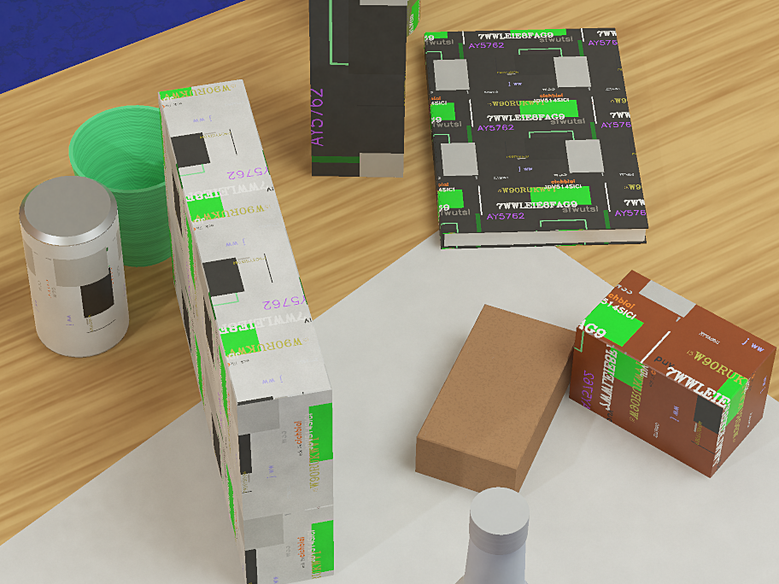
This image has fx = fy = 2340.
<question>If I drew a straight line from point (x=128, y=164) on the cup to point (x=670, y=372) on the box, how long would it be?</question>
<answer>44 cm</answer>
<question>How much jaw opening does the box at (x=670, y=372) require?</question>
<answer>10 cm</answer>
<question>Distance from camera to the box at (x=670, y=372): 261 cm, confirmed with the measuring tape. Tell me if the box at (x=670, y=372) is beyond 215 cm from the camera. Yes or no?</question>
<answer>yes</answer>
